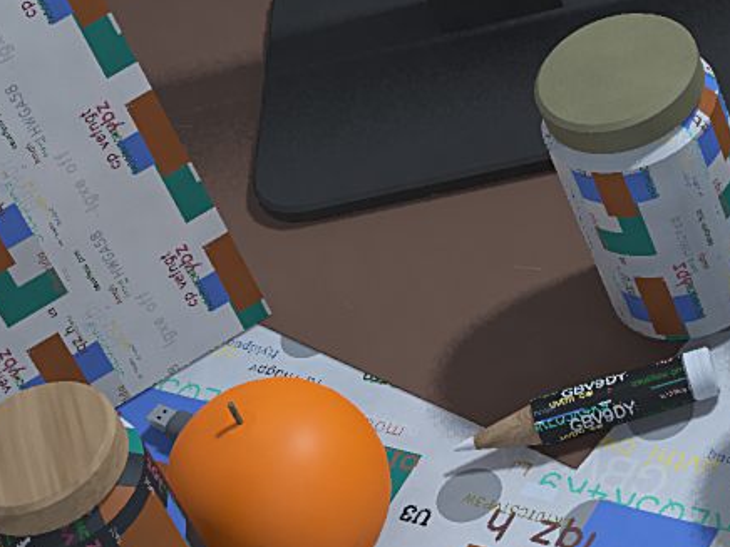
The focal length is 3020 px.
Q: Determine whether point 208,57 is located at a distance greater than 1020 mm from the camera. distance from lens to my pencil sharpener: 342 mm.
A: yep
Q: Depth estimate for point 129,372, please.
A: 1216 mm
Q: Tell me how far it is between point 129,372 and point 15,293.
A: 68 mm
